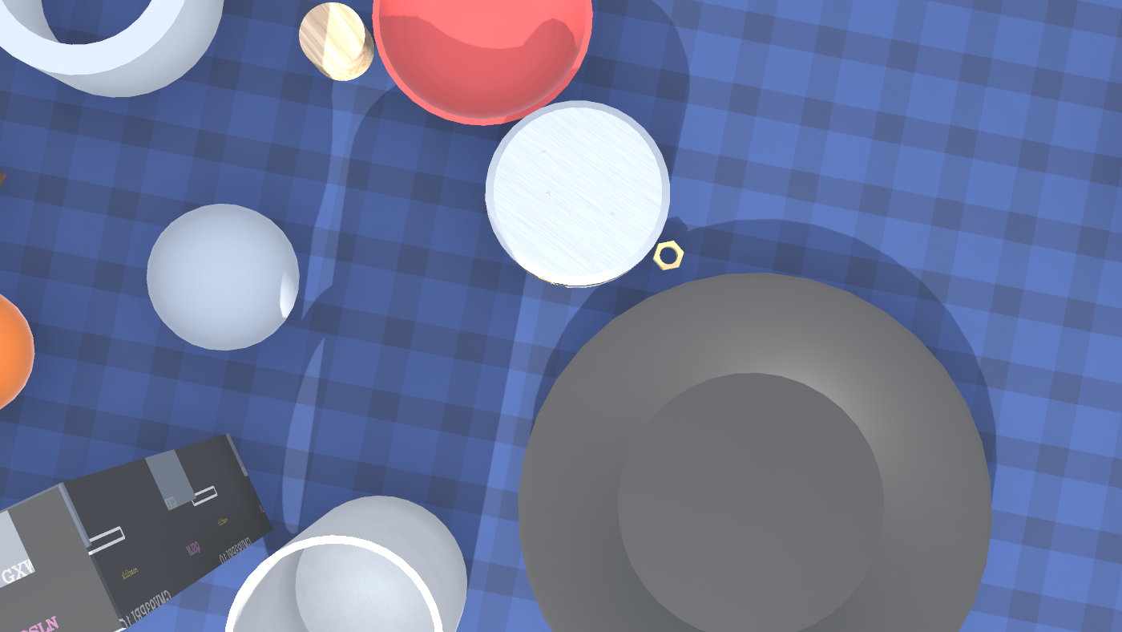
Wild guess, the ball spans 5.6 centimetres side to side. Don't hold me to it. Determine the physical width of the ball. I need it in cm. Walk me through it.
Depth ≈ 50.7 cm
Opposite edges: (170, 223), (276, 330)
Apparent size = sqrt((276 - 170)^2 + (330 - 223)^2) = 151 px
Focal length ≈ 1140 px
Real size = depth * apparent size / focal length = 50.7 * 151 / 1140 = 6.7 cm
